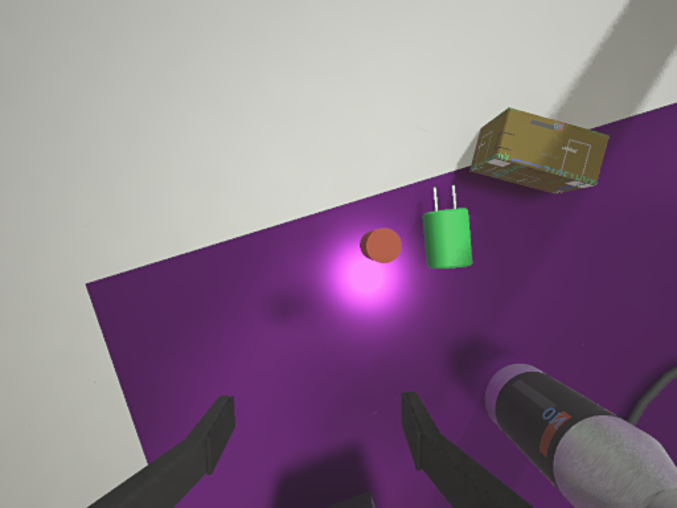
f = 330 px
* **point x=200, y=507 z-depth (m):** 0.239
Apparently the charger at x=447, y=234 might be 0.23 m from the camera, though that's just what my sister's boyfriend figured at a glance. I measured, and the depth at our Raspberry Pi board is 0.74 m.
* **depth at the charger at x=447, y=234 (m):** 0.212
